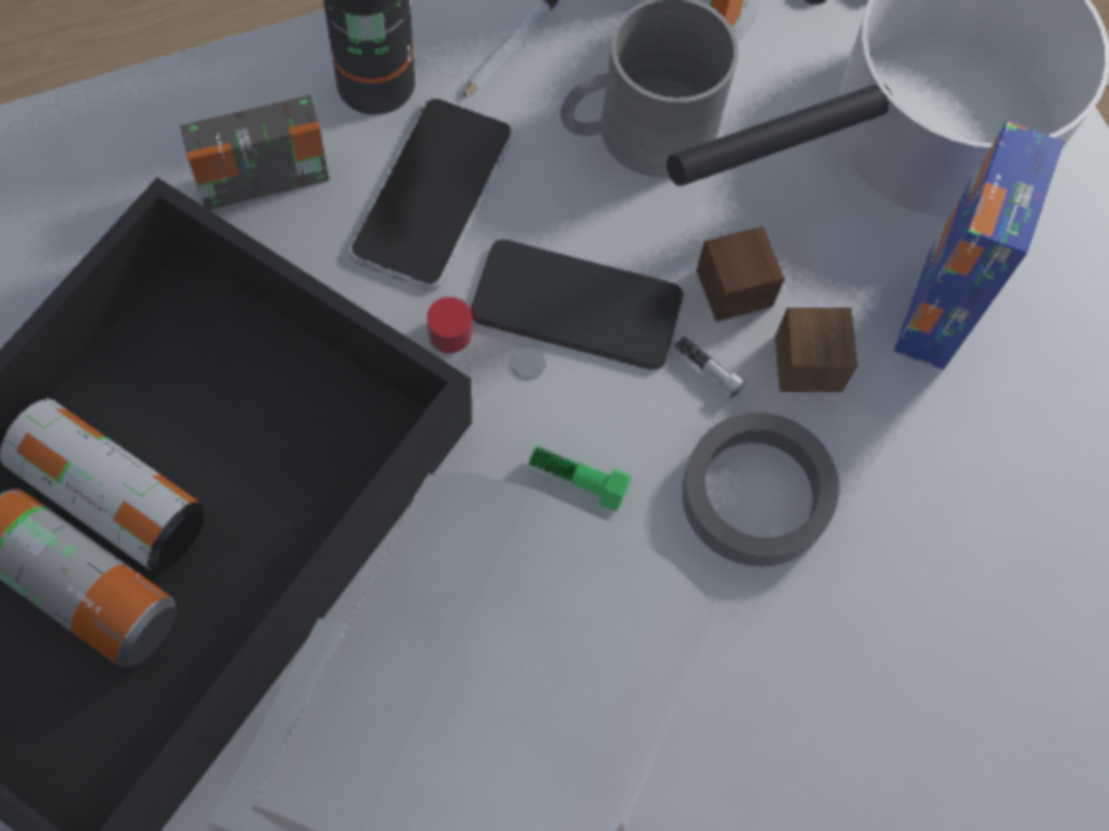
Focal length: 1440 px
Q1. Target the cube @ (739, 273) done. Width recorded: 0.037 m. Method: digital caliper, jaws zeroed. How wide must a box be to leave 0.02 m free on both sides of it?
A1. That comes to 0.077 m.

